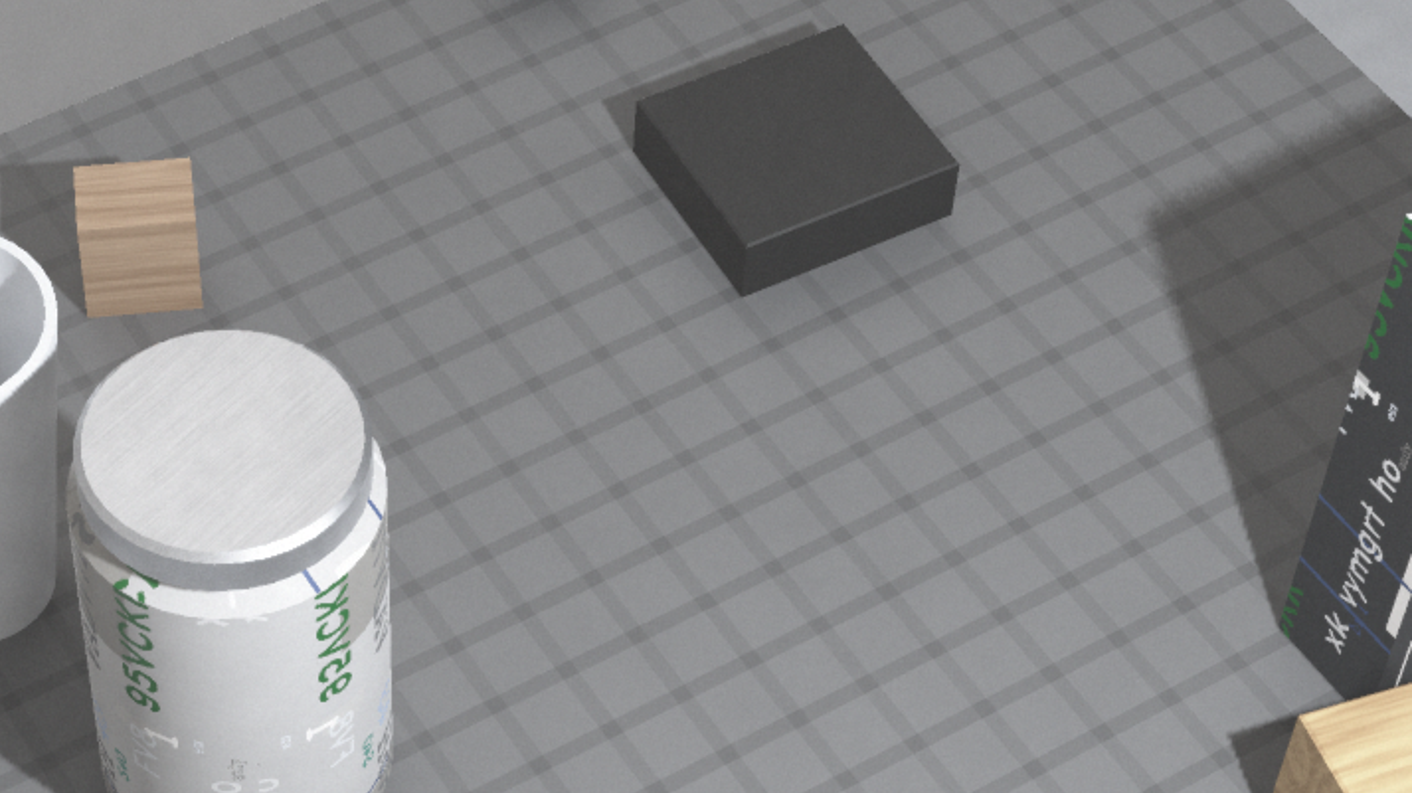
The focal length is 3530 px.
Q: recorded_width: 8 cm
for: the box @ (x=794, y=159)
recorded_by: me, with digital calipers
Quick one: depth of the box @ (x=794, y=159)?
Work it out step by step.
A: Physical span = 8.0 cm (given)
Edges: (674, 205), (913, 110)
Span in the image = √((913 − 674)² + (205 − 110)²) = 257 px
Depth = focal length × physical span / span in the image = 3530 × 8.0 / 257 = 109.9 cm
